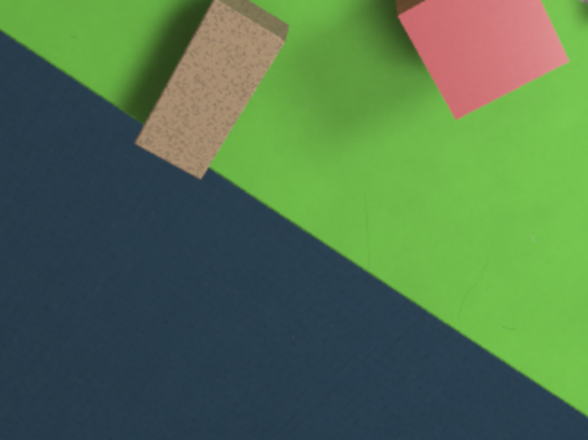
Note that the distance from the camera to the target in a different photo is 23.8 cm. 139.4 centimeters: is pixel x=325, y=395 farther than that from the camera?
yes

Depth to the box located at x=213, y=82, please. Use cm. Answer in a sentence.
The distance from the camera to the box located at x=213, y=82 is 39 centimeters.

